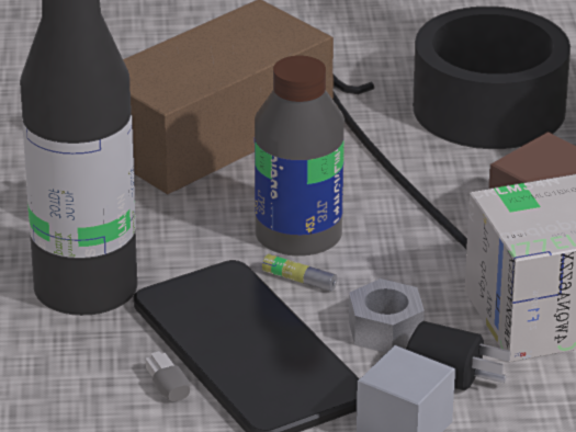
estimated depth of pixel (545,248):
1.34m
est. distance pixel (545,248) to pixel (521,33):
0.29m
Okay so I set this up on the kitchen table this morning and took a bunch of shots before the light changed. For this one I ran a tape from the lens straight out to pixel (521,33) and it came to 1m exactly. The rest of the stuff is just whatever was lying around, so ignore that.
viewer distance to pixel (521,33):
1m
